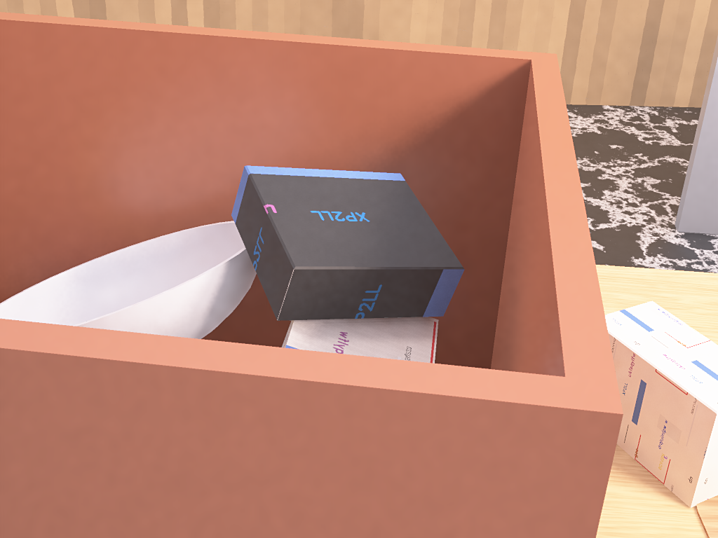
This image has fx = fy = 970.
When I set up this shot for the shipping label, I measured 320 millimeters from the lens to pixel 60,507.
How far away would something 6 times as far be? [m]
1.92 m
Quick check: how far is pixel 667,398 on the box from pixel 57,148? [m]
approximately 0.42 m
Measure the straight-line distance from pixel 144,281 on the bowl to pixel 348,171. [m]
approximately 0.167 m
